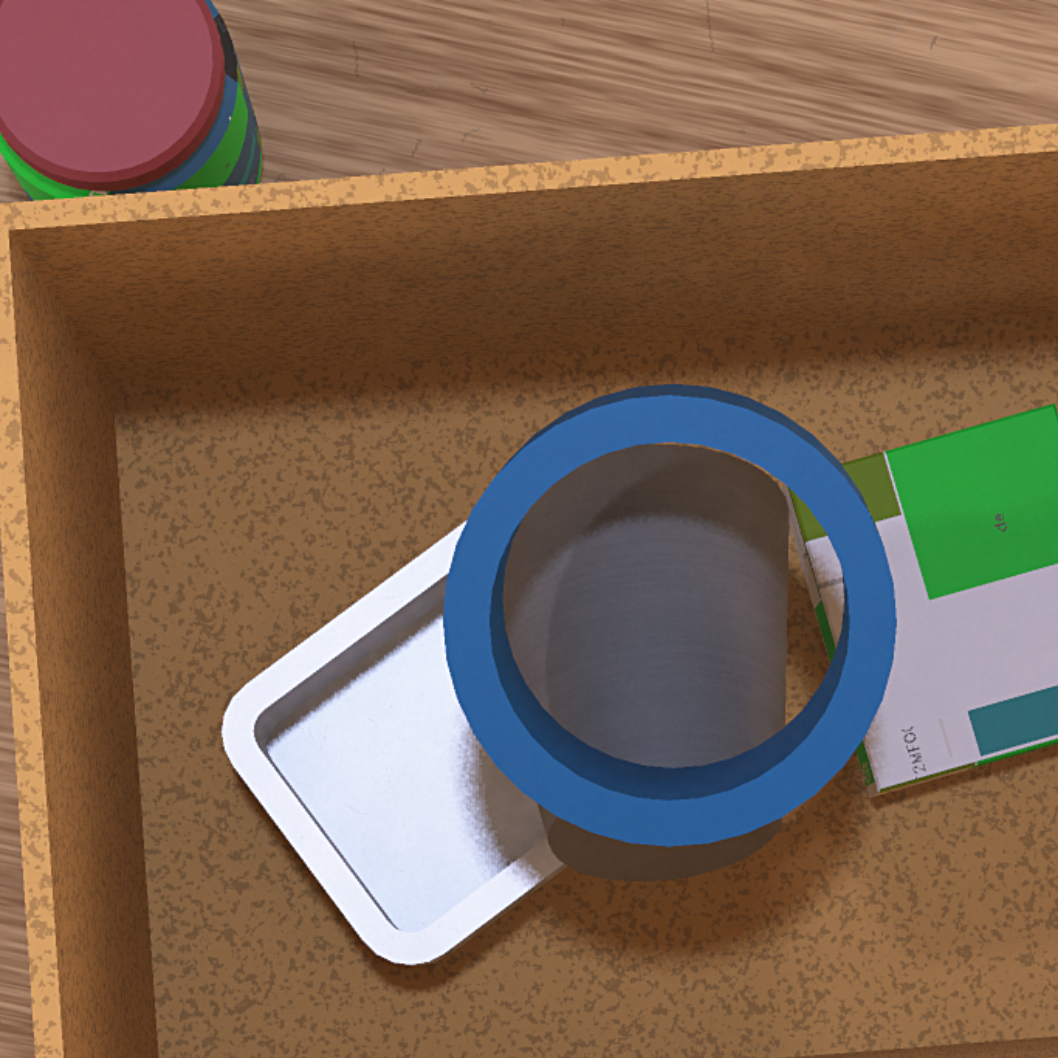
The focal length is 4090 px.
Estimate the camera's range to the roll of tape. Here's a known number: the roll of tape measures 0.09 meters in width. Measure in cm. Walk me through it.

True span: about 9.0 cm (as stated)
Edge pixels: (510, 779), (833, 456)
Apparent span = sqrt((833 - 510)^2 + (779 - 456)^2) = 457 px
Distance from the camera = focal length * true span / apparent span = 4090 * 9.0 / 457 = 80.5 cm
